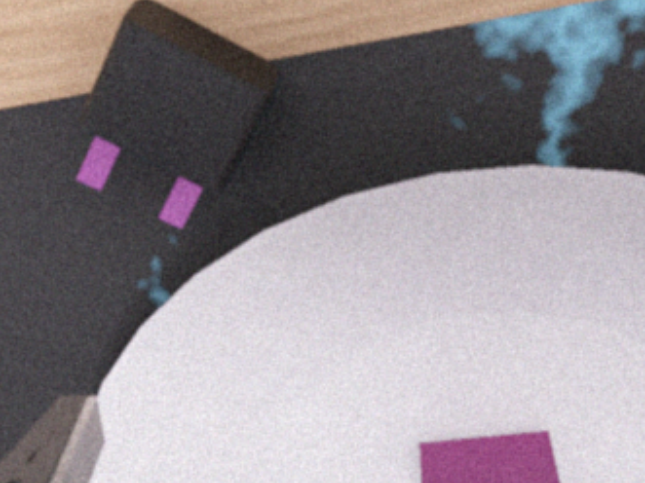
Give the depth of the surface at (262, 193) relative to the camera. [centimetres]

24.7

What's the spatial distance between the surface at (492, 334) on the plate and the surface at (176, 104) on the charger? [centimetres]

11

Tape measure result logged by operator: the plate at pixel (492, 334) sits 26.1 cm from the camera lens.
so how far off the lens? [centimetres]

26.1

